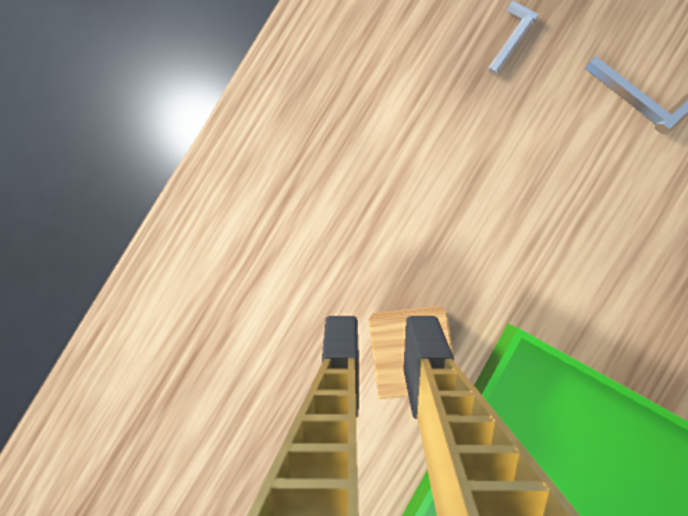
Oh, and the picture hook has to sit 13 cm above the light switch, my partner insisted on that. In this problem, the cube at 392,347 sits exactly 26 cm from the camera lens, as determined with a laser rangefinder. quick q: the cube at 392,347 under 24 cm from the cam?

no

